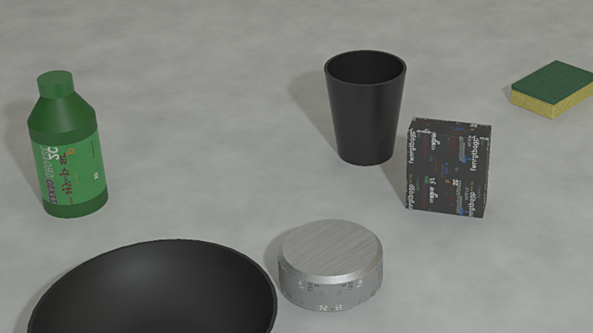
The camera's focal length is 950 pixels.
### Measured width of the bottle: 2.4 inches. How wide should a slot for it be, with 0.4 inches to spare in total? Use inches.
2.8

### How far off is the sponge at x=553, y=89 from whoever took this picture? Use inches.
43.5

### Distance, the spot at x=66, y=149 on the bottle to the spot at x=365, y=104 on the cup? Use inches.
11.4

